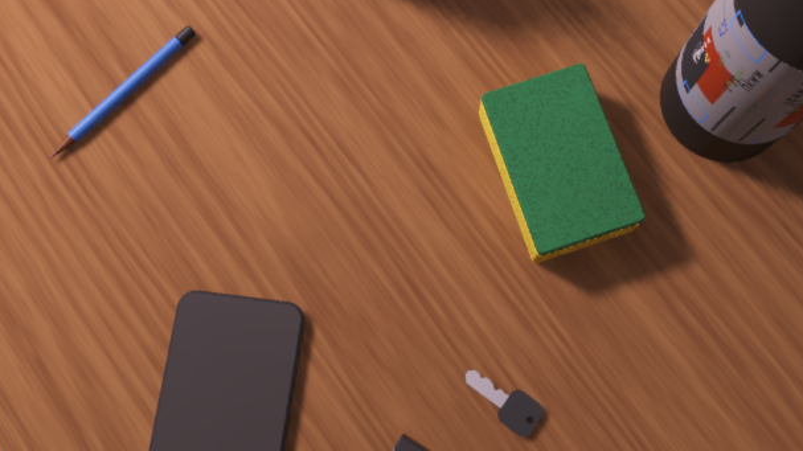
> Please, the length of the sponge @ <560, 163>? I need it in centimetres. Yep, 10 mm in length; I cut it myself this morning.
That 10 mm doesn't fit this picture. I'd estimate 10 centimeters.
